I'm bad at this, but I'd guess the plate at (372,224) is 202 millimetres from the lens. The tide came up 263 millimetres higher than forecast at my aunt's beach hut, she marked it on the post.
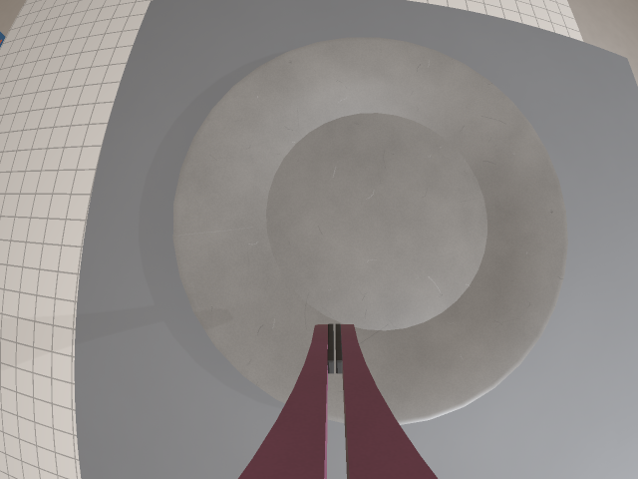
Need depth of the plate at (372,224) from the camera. approx. 201 millimetres
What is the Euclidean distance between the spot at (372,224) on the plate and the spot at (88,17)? approx. 285 millimetres
